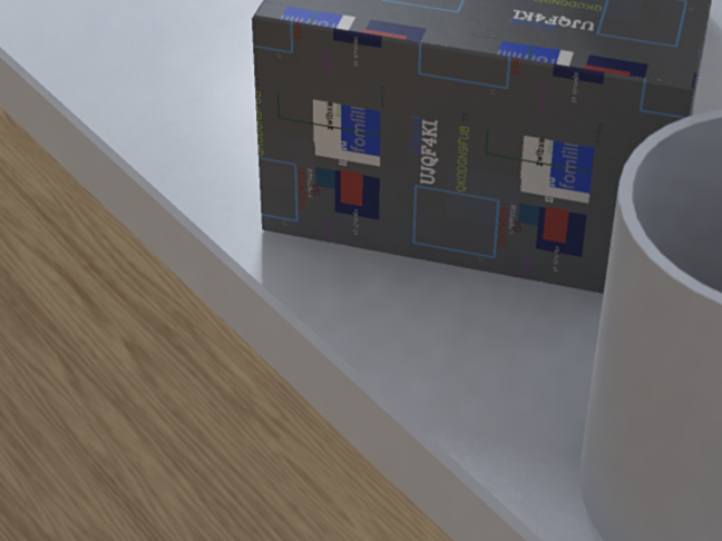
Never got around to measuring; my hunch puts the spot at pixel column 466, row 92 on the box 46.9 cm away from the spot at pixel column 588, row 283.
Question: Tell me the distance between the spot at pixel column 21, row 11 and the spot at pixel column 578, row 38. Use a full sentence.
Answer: Measured point to point, the spot at pixel column 21, row 11 and the spot at pixel column 578, row 38 are 24.2 cm apart.

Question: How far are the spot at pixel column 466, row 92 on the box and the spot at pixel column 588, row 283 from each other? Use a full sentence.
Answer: From the spot at pixel column 466, row 92 on the box to the spot at pixel column 588, row 283 it is 7.3 cm.

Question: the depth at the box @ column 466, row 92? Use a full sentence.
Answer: The depth of the box @ column 466, row 92 is 41.5 cm.

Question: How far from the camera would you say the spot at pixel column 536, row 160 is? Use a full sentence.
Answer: The range from the camera to the spot at pixel column 536, row 160 is 42.3 cm.

